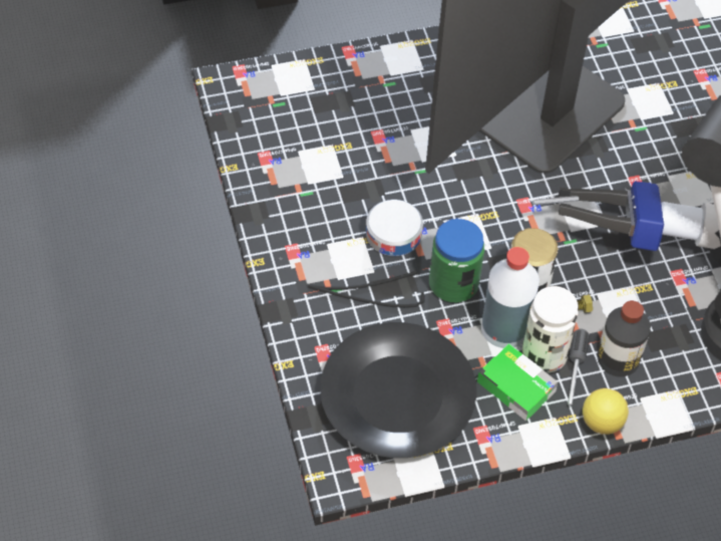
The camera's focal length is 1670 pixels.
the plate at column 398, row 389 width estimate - 0.22 m
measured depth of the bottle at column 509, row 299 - 2.31 m
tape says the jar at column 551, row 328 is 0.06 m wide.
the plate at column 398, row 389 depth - 2.27 m
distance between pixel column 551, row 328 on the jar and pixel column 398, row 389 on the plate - 0.23 m
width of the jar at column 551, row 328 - 0.06 m
